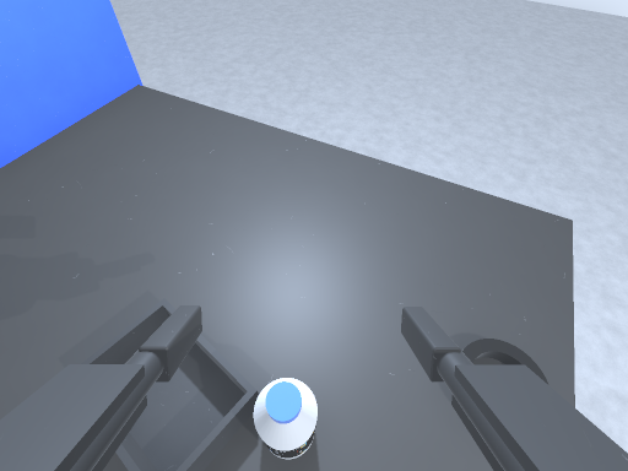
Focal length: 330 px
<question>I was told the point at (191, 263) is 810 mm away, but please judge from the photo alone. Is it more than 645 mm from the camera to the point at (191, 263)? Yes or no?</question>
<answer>no</answer>
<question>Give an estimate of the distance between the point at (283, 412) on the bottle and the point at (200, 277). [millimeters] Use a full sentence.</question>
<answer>The straight-line distance between the point at (283, 412) on the bottle and the point at (200, 277) is 292 mm.</answer>
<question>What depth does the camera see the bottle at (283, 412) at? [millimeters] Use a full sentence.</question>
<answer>The range from the camera to the bottle at (283, 412) is 269 mm.</answer>
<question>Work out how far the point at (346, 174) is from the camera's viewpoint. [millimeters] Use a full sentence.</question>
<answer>Seen from the camera, the point at (346, 174) lies at a depth of 662 mm.</answer>
